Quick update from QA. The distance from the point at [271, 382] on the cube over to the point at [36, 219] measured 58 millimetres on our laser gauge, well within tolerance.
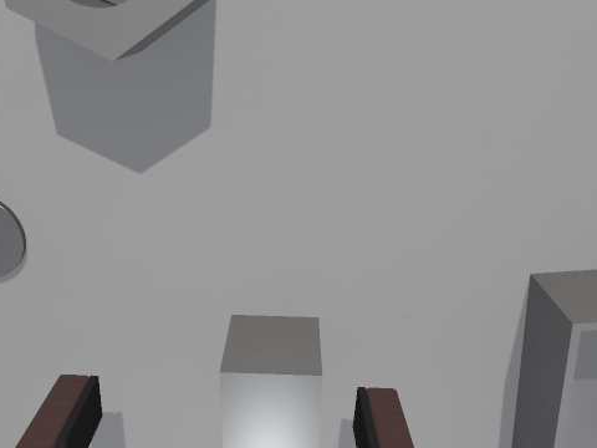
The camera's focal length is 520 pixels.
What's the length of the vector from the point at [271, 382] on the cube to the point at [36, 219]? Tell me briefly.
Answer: 58 millimetres, going by the figure you gave.
